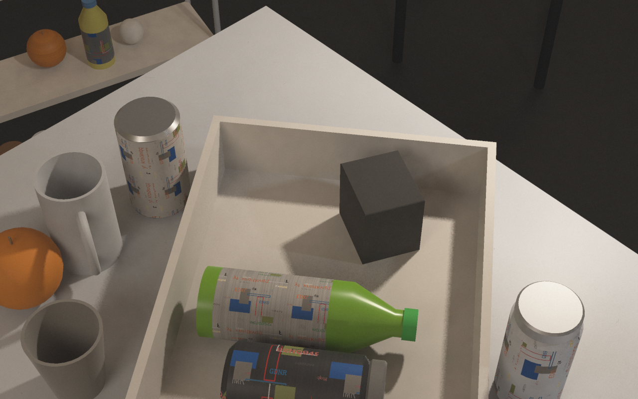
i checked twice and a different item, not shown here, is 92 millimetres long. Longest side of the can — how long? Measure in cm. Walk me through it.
Depth ≈ 102.0 cm
Endpoints: (142, 97), (167, 217)
Apparent span = sqrt((167 - 142)^2 + (217 - 97)^2) = 123 px
Focal length ≈ 980 px
True span = depth * apparent span / focal length = 102.0 * 123 / 980 = 12.8 cm
